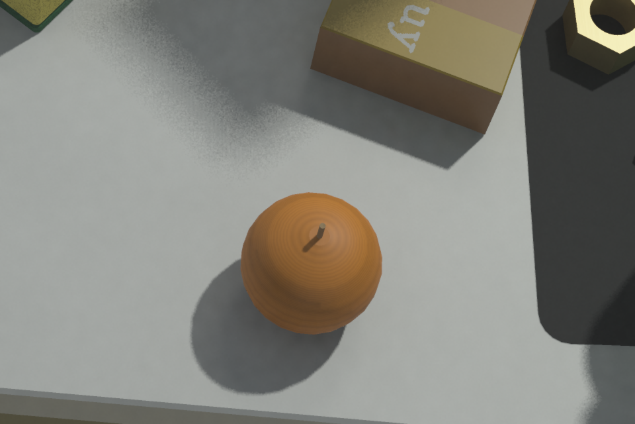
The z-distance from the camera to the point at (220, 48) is 84.1 centimetres.
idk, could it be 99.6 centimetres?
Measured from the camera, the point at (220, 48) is 84.1 centimetres away.
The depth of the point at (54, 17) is 83.5 centimetres.
